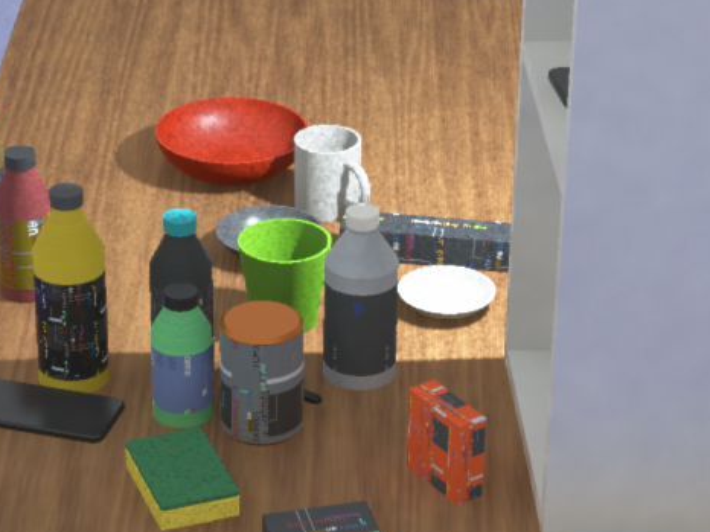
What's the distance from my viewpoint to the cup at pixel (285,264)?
7.5 feet.
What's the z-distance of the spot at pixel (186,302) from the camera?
7 feet.
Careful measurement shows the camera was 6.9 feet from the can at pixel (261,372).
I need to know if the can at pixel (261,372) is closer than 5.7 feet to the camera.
No.
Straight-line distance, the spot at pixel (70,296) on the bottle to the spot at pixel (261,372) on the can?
0.6 feet.
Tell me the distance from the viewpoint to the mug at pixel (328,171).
8.2 feet.
